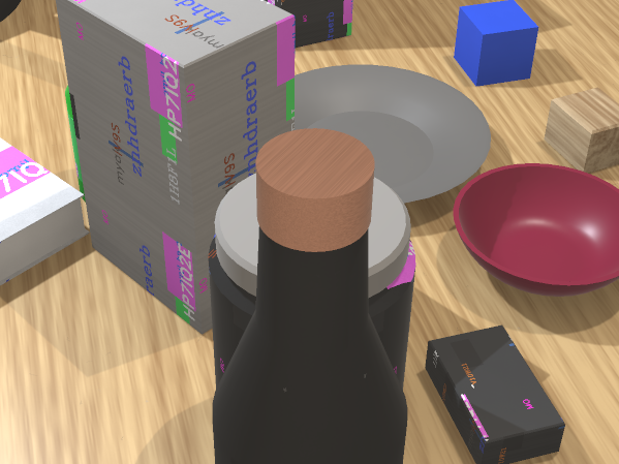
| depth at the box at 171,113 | 46.4 cm |
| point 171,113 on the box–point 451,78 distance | 31.9 cm |
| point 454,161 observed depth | 64 cm |
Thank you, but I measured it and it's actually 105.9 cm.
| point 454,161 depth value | 105.9 cm |
